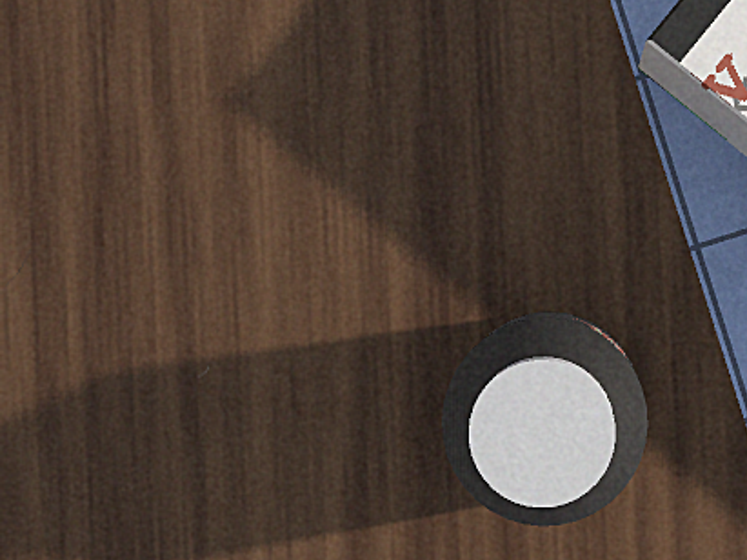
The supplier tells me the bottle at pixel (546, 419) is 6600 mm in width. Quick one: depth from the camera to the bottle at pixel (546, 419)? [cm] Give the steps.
6600 mm can't be right, so I'll go by the picture.
True size ≈ 4.5 cm
Edges: (458, 478), (631, 363)
Size in pixels = √((631 - 458)² + (478 - 363)²) = 208 px
Focal length ≈ 1970 px
Distance from the camera = focal length · true size / size in pixels = 1970 · 4.5 / 208 = 42.6 cm
